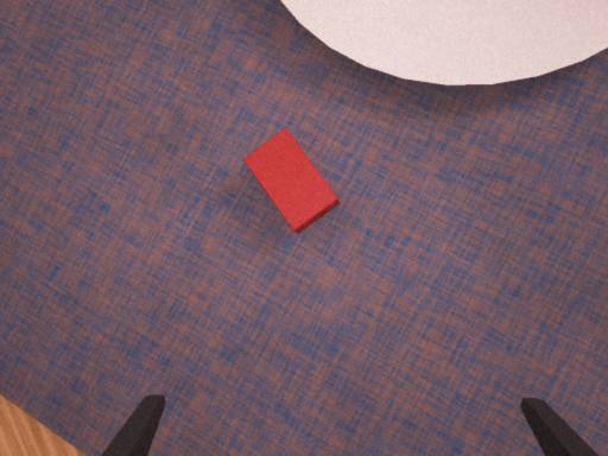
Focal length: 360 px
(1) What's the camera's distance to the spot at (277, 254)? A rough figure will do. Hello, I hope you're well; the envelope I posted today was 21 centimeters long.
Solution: 18 centimeters
